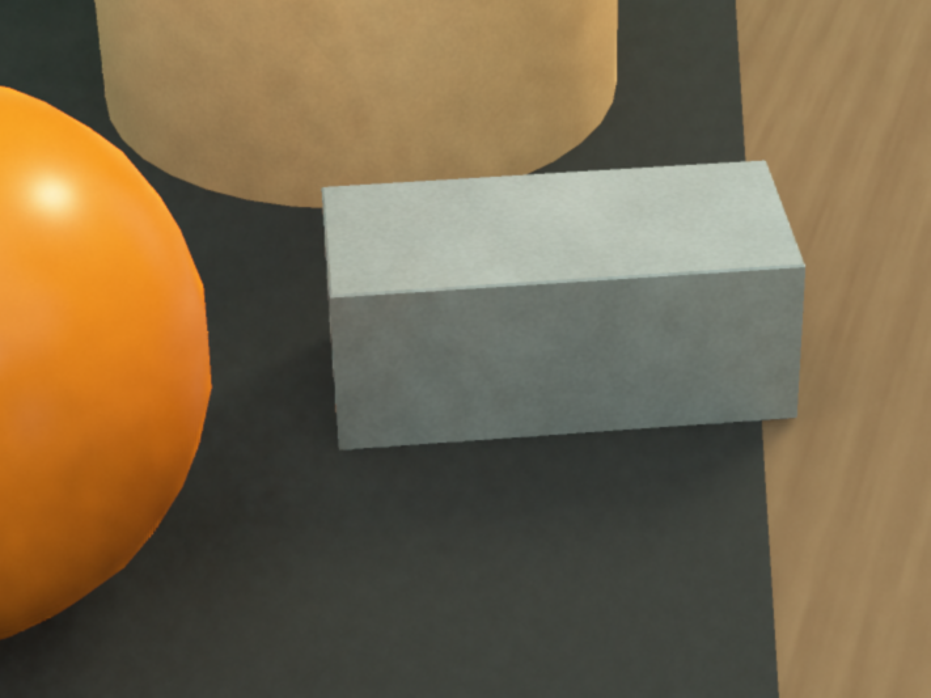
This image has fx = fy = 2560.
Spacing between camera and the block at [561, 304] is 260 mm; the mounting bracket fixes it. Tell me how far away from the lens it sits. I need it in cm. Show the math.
Depth = 26.0 cm (given)
No estimate is needed, so the answer is 26.0 cm.
